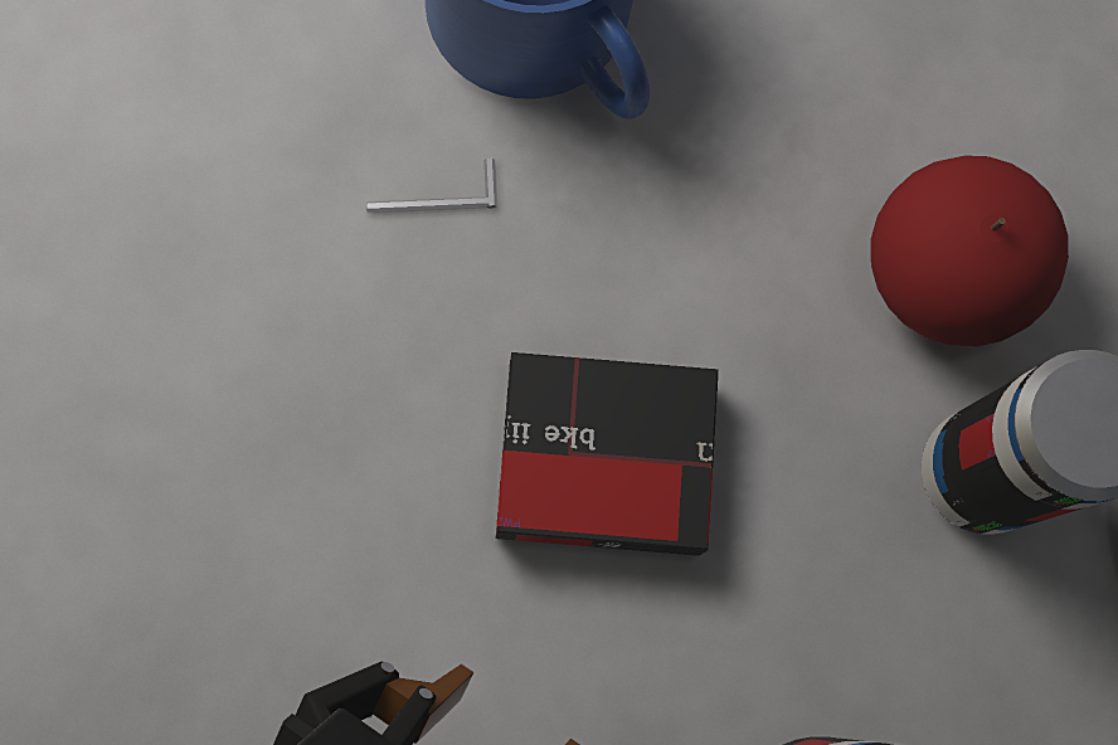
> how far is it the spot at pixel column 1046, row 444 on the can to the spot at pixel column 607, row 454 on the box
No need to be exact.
They're about 18 centimetres apart.
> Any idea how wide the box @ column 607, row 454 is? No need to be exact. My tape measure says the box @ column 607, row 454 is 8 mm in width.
About 8 centimetres, going by the photo. Is 8 mm a typo?
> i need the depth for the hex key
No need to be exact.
That's 75 centimetres.
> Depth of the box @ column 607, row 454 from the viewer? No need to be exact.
About 70 centimetres from the camera.
